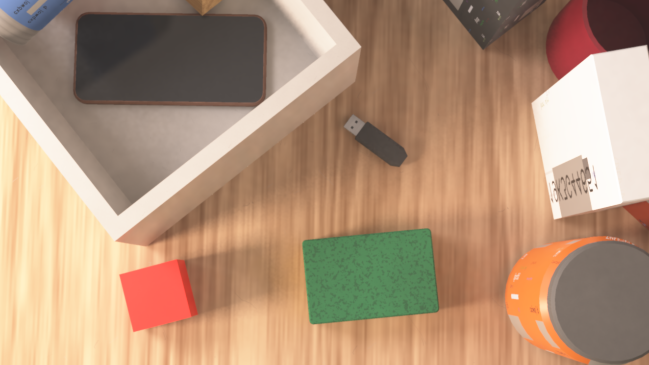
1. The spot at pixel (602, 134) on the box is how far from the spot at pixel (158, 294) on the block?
~32.2 centimetres.
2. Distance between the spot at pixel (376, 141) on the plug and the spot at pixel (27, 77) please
~25.9 centimetres.
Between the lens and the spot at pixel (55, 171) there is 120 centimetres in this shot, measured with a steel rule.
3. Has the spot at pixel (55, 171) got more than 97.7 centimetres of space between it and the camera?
Yes.
